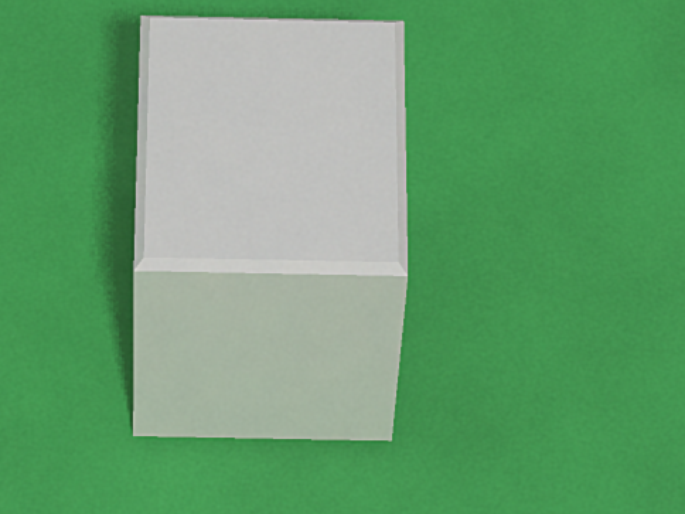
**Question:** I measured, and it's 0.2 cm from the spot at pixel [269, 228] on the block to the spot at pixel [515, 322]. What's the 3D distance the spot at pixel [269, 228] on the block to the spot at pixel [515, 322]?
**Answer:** That 0.2 cm doesn't fit this picture. I'd estimate 6.6 cm.

